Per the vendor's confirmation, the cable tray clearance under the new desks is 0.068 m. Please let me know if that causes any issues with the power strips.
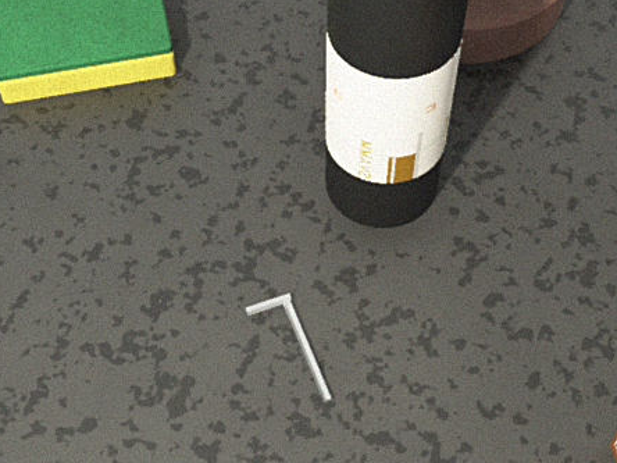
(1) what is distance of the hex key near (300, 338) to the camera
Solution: Its depth is about 0.505 m.
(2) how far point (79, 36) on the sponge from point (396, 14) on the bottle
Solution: The distance is about 0.234 m.
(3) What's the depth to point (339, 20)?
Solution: Maybe 0.438 m.
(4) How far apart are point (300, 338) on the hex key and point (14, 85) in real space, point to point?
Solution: About 0.221 m apart.
